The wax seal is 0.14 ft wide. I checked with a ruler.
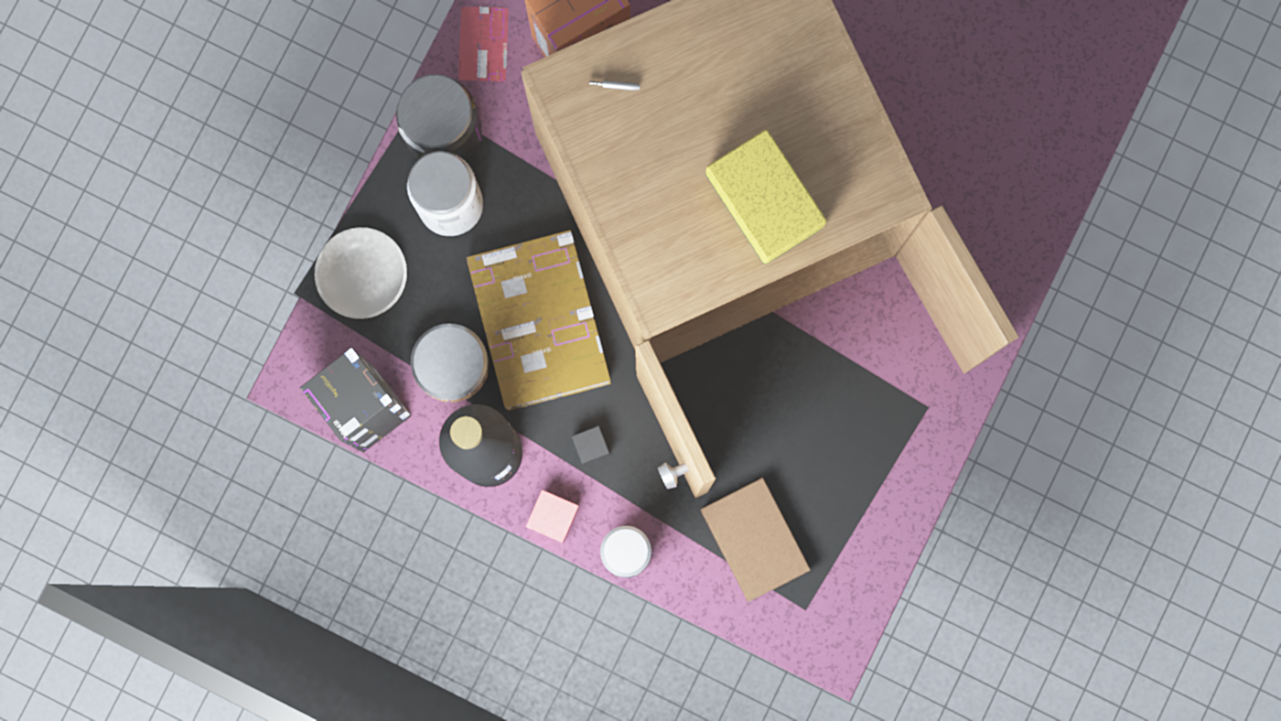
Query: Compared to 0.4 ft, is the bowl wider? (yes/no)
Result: No.
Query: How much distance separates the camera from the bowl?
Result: 7.7 ft.
